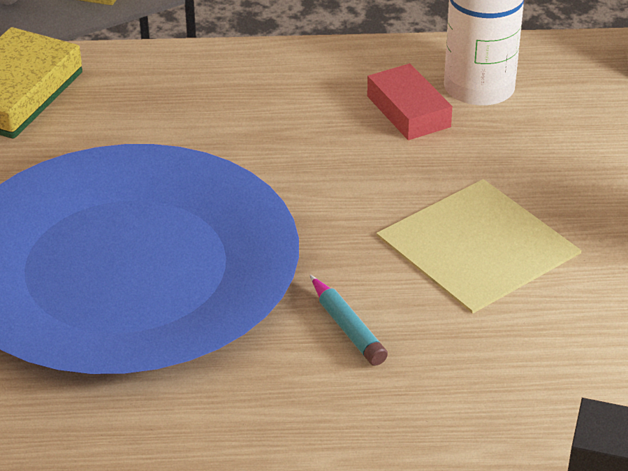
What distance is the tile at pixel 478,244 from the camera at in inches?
Roughly 44.7 inches.
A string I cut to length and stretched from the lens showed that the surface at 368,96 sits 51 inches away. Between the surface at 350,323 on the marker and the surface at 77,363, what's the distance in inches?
Roughly 7.4 inches.
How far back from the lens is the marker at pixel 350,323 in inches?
Roughly 41.9 inches.
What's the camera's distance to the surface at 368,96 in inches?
51 inches.
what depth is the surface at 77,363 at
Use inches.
Roughly 40.6 inches.
